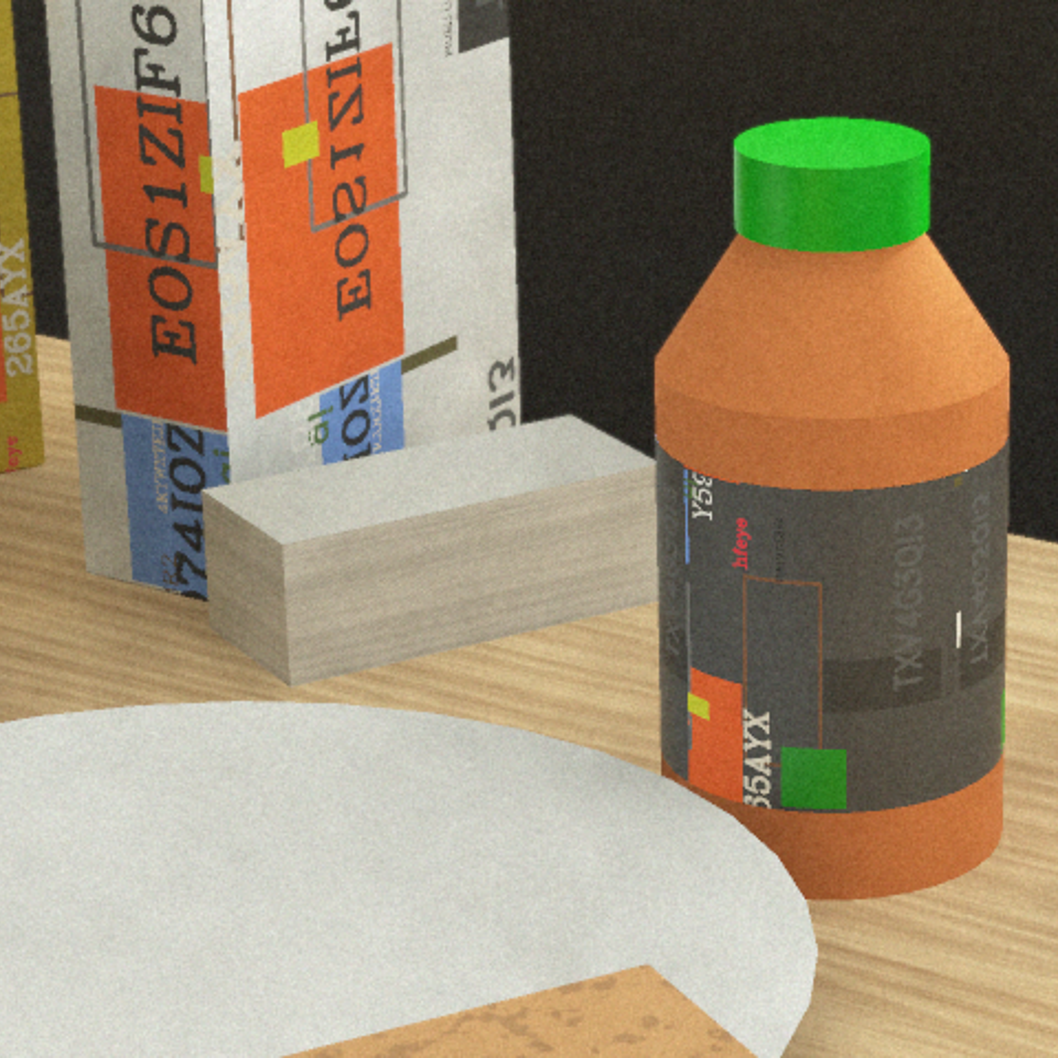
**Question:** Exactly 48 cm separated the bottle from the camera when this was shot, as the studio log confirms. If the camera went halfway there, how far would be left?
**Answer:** 24 cm

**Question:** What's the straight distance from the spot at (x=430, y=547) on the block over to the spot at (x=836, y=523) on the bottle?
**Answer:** 10.6 cm

